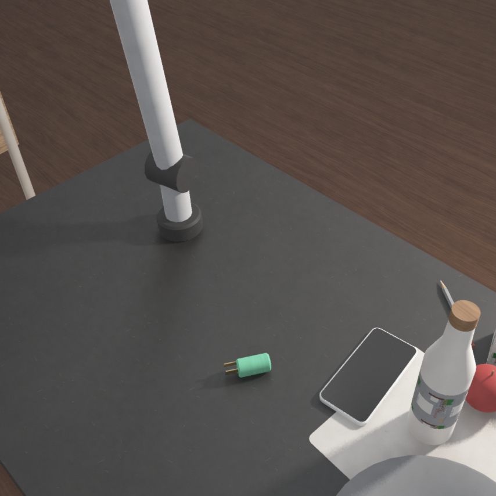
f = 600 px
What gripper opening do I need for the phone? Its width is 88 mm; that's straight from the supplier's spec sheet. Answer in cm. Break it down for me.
Actual size = 8.8 cm (given)
No estimate is needed, so the answer is 8.8 cm.
